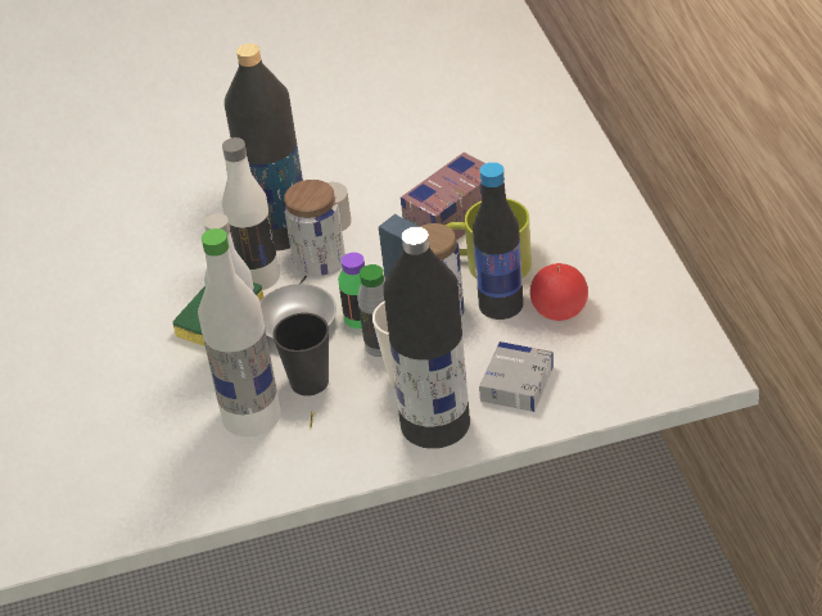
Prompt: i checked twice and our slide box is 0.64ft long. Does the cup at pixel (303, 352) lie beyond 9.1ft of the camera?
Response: No.

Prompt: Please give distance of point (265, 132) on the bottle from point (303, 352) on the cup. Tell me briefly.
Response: roughly 1.1ft

